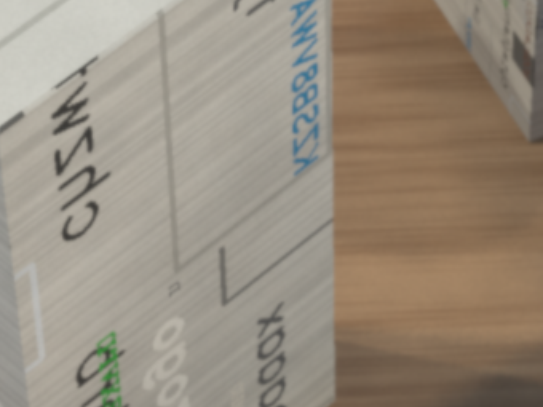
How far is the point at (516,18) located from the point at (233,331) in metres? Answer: 0.134
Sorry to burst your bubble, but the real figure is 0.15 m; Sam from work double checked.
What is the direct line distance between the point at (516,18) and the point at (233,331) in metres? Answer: 0.15
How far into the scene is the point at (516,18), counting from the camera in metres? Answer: 1.02
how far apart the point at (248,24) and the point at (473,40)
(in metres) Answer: 0.226
